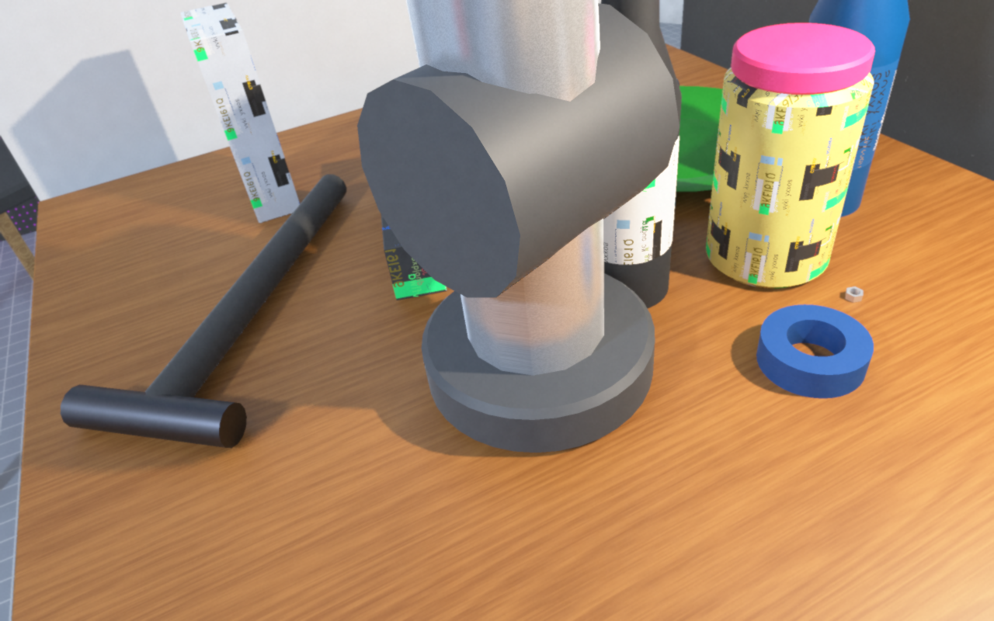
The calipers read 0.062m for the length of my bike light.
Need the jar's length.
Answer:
0.164m
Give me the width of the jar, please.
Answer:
0.08m
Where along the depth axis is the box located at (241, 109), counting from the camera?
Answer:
0.549m
